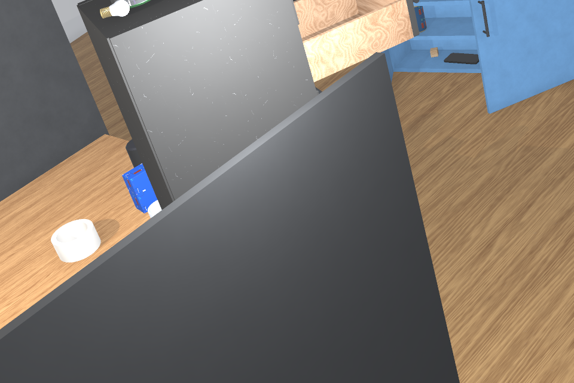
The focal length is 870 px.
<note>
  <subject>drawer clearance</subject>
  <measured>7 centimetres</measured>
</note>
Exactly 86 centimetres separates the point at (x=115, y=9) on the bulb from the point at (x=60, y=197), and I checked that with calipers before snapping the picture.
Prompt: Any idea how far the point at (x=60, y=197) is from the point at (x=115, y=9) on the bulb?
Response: The direct distance between the point at (x=115, y=9) on the bulb and the point at (x=60, y=197) works out to 86 centimetres.

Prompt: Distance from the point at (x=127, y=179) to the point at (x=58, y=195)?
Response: A string stretched from the point at (x=58, y=195) to the point at (x=127, y=179) would measure 30 centimetres.

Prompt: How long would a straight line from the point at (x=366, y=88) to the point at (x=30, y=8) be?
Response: The vector from the point at (x=366, y=88) to the point at (x=30, y=8) has a length of 105 centimetres.

